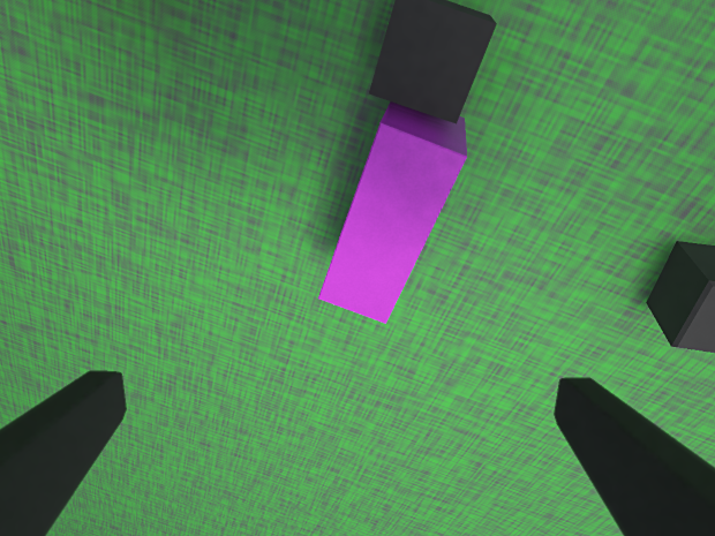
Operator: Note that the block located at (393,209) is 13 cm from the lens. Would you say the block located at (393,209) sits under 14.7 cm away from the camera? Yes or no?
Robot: yes
